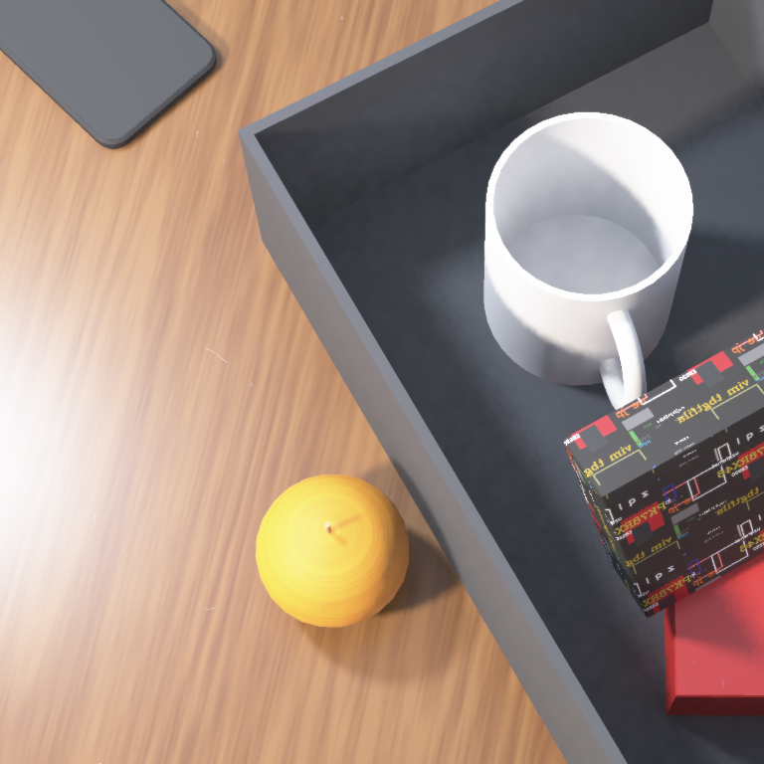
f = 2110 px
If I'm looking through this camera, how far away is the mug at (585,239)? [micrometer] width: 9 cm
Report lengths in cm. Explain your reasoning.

Real size ≈ 9.0 cm (as stated)
Edges: (485, 230), (677, 278)
Apparent size = √((677 - 485)² + (278 - 230)²) = 198 px
Distance from the camera = focal length · real size / apparent size = 2110 · 9.0 / 198 = 95.9 cm
